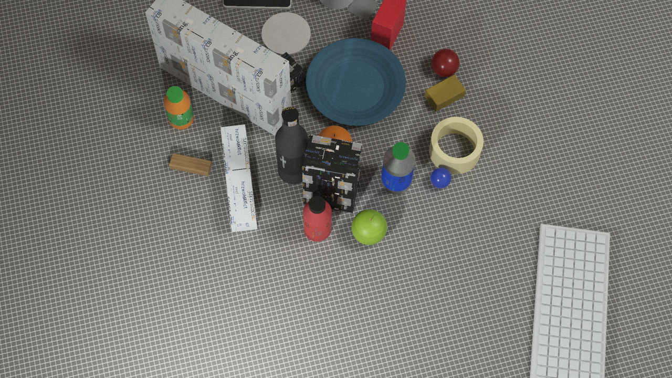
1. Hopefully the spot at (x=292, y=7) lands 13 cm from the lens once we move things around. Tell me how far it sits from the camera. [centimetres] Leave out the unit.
221
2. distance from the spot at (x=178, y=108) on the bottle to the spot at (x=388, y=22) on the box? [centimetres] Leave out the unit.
44
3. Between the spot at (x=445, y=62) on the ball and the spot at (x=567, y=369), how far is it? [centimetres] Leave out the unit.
63
